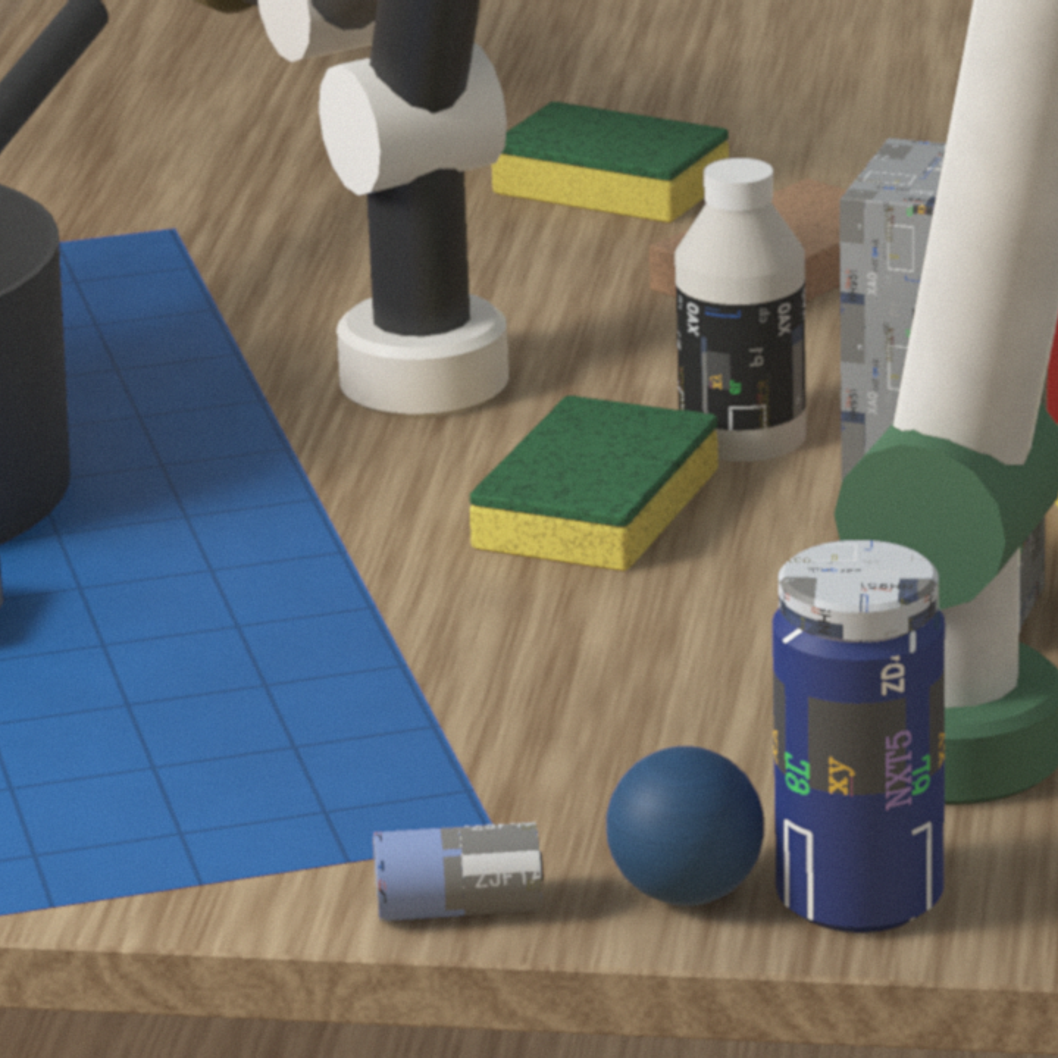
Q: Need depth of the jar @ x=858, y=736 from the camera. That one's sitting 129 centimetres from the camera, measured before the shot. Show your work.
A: Distance ≈ 129.0 cm (your figure)
So the depth is 129.0 cm.
